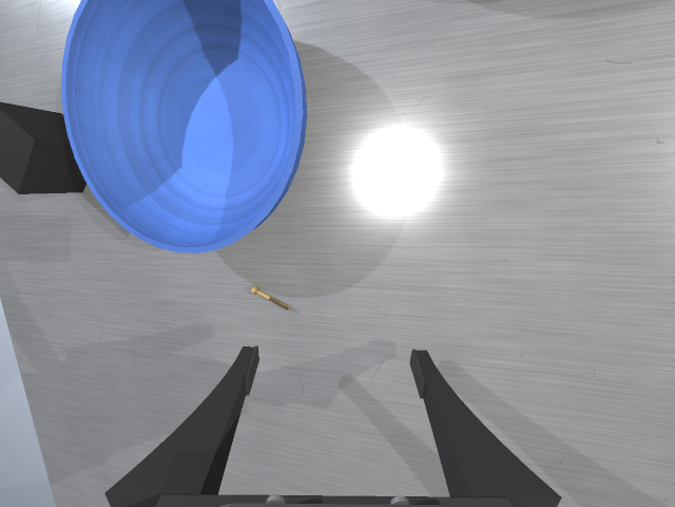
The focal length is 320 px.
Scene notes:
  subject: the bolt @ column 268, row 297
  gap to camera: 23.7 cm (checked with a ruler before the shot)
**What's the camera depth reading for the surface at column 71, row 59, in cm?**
19.1 cm

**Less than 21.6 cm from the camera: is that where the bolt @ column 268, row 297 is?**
no

